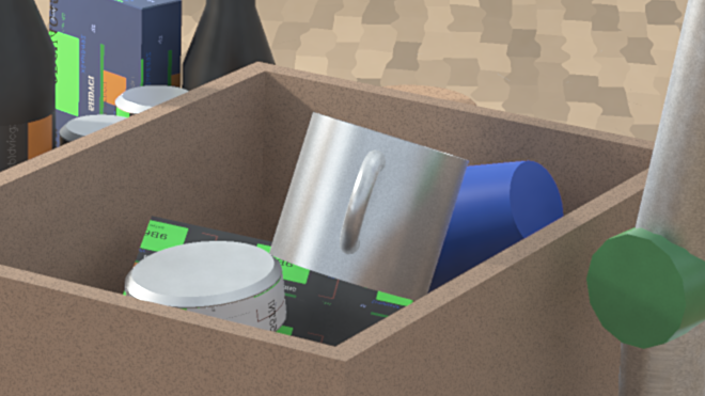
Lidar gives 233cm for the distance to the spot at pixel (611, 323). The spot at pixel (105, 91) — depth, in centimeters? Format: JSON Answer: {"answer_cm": 289}
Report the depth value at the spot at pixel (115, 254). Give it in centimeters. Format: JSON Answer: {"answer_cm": 257}
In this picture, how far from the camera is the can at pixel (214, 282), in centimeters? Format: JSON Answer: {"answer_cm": 239}
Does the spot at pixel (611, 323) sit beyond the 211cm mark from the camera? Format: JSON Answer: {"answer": true}
